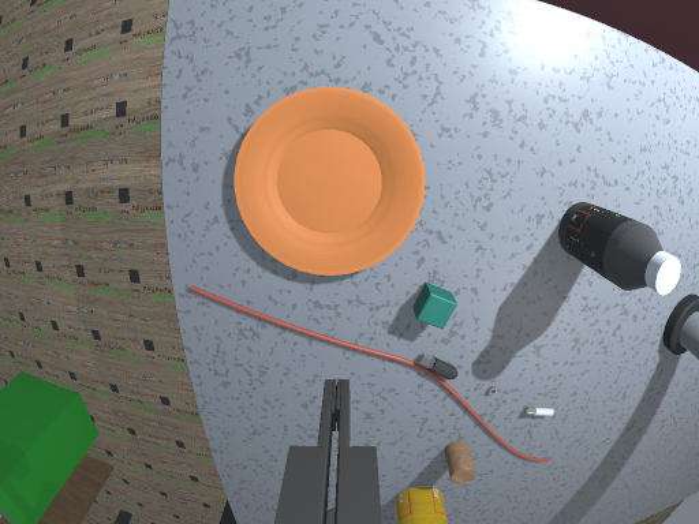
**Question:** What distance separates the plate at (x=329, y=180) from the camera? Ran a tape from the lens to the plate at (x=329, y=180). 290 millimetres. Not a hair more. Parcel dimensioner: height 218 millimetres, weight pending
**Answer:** 290 millimetres

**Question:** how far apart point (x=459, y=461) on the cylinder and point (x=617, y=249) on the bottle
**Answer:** 301 millimetres

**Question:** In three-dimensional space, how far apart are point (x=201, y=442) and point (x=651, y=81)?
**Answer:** 2235 millimetres

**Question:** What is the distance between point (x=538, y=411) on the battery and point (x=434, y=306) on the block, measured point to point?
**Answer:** 230 millimetres

